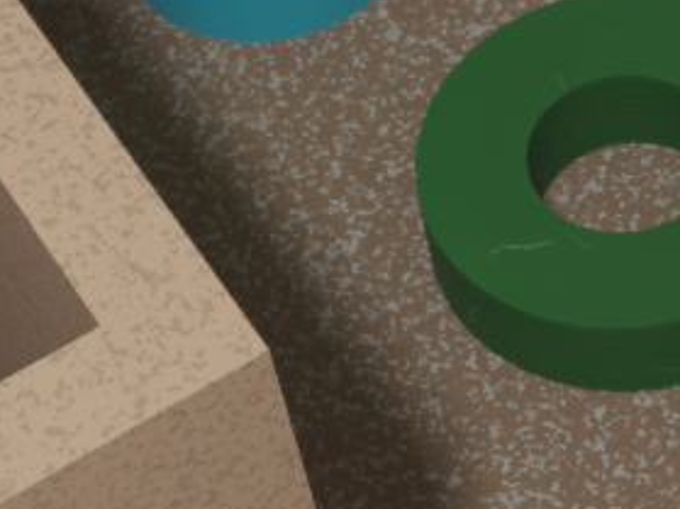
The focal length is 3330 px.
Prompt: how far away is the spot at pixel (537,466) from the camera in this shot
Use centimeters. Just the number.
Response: 53.6

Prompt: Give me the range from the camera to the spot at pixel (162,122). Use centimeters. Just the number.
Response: 58.8

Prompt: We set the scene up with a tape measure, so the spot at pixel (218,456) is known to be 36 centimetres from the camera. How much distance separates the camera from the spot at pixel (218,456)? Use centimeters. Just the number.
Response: 36

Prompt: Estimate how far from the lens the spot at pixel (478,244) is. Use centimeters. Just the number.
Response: 54

